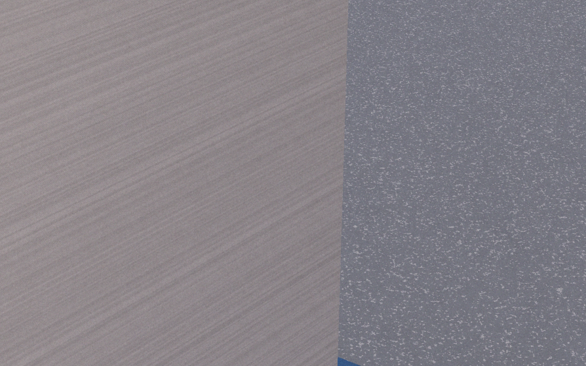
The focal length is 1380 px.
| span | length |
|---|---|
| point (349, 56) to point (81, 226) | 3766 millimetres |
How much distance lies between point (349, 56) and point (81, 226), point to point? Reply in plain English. Measured point to point, point (349, 56) and point (81, 226) are 3766 millimetres apart.
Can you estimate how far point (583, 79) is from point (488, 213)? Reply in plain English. The direct distance between point (488, 213) and point (583, 79) works out to 895 millimetres.
